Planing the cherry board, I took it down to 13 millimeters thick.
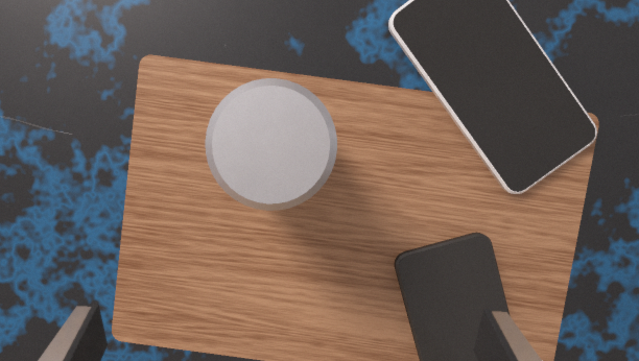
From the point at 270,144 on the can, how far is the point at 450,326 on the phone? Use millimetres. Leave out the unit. 220
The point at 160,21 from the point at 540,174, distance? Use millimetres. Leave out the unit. 296
